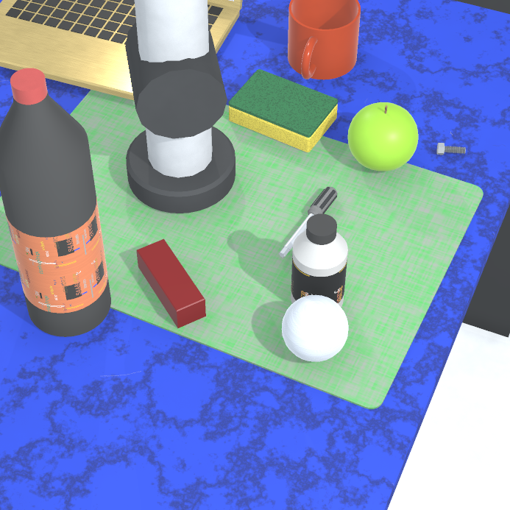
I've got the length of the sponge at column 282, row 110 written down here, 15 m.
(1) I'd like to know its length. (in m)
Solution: Roughly 0.12 m. The 15 m figure must have the wrong number or unit.
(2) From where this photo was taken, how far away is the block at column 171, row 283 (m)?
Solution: 1.24 m
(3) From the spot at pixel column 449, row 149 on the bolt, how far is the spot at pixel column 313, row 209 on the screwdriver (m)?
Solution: 0.19 m
